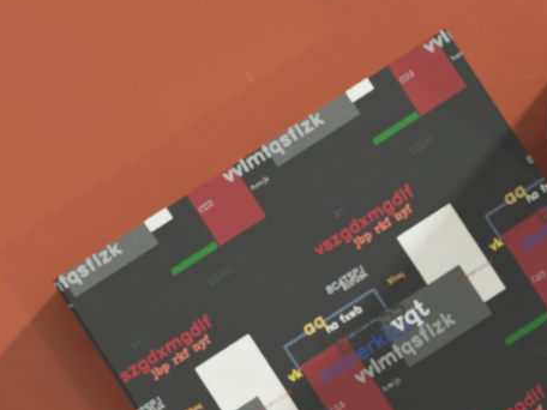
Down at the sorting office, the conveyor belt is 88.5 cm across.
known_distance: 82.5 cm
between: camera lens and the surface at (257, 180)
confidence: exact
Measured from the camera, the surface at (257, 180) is 82.5 cm away.
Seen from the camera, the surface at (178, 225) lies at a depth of 82.4 cm.
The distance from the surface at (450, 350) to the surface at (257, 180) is 6.8 cm.
